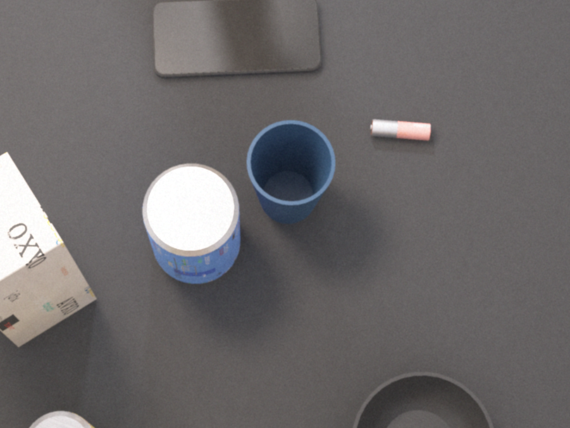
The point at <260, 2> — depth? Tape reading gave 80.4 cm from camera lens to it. 80.4 cm.
